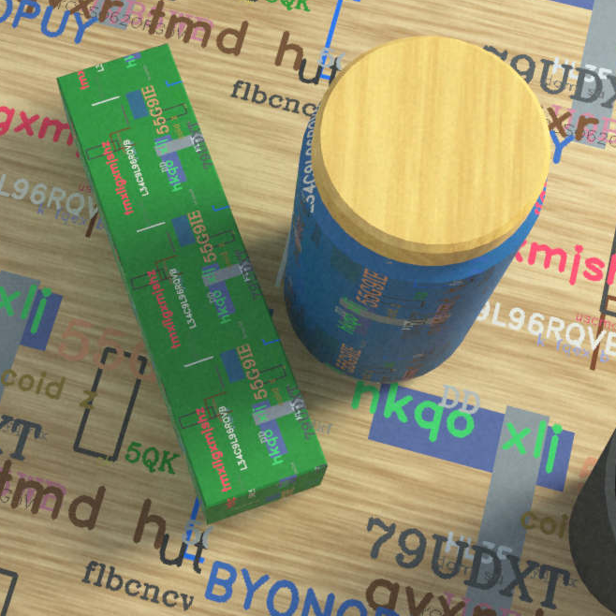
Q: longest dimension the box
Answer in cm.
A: 18 cm
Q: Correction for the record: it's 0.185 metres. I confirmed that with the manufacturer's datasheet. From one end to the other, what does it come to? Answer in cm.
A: 18.5 cm
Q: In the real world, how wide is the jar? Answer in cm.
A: 7.5 cm
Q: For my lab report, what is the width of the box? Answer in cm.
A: 4.8 cm
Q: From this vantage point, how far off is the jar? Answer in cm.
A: 39.5 cm
